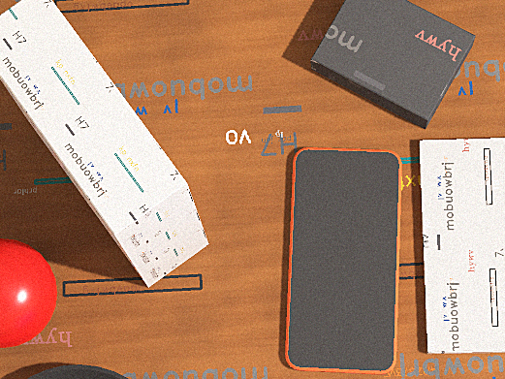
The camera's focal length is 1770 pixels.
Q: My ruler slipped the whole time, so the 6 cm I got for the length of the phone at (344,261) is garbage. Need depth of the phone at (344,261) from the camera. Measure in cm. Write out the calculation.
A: Real size ≈ 16.0 cm
Endpoints: (340, 373), (349, 148)
Size in the image = √((349 − 340)² + (373 − 148)²) = 225 px
Distance = focal length × real size ÷ size in the image = 1770 × 16.0 ÷ 225 = 125.9 cm
